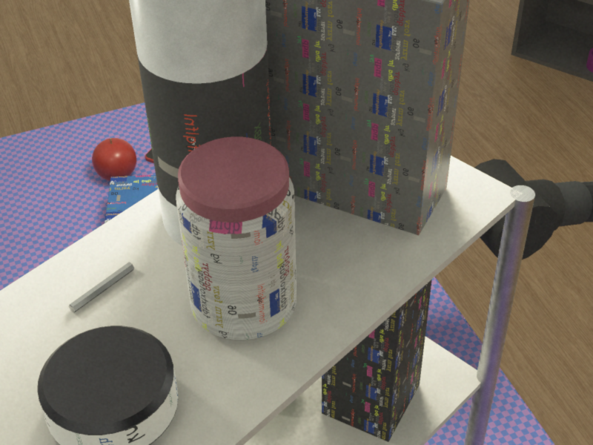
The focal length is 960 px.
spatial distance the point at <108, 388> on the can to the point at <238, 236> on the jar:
12.3cm
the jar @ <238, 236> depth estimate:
58.7cm
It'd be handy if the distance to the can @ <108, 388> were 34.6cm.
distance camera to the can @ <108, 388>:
59cm
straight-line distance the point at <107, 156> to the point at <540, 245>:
67.5cm
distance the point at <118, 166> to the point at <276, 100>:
81.9cm
